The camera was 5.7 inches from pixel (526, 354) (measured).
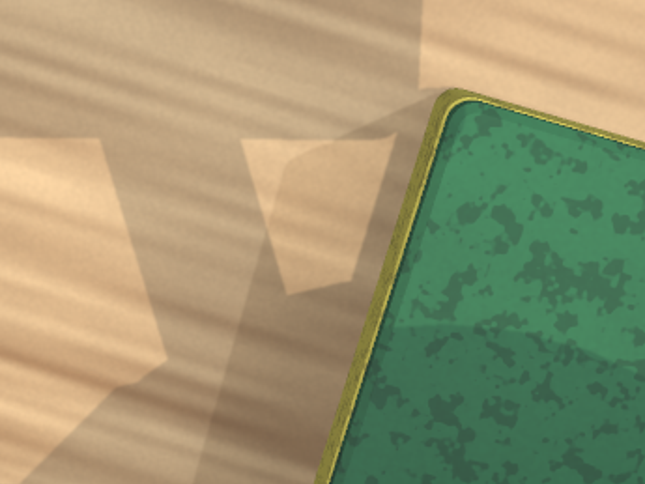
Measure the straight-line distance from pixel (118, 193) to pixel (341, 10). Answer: I get 1.6 inches.
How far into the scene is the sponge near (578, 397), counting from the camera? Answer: 5.7 inches from the camera.
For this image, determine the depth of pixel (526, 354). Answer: Depth: 5.7 inches.
